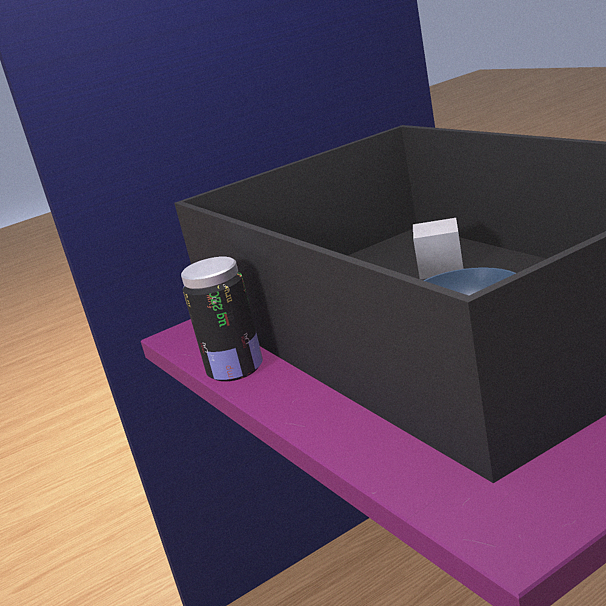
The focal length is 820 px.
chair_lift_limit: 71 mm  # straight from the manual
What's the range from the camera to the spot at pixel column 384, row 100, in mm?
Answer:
1539
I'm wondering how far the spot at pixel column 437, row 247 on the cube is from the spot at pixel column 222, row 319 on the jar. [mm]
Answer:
341
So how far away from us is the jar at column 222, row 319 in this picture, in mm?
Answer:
939
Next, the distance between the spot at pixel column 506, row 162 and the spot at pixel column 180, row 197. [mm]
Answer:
540
